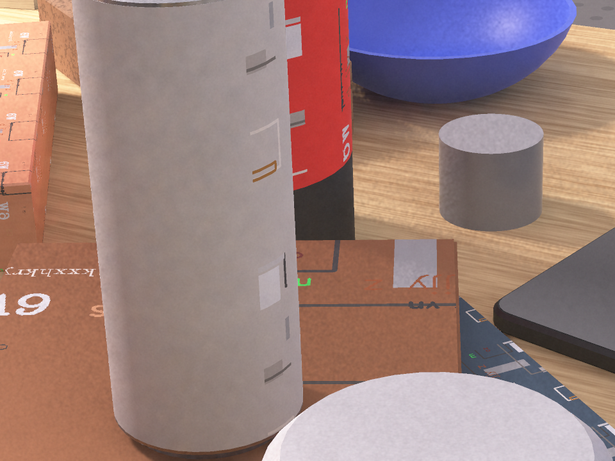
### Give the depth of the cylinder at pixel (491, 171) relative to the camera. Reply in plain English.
Roughly 68 cm from the viewpoint.

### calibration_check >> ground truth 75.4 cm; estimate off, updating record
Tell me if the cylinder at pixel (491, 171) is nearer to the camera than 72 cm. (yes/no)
no

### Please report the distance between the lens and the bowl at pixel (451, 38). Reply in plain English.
96.5 cm from the camera.

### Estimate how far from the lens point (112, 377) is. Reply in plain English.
53.4 cm from the camera.

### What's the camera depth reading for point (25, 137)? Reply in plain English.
The depth is 77.8 cm.

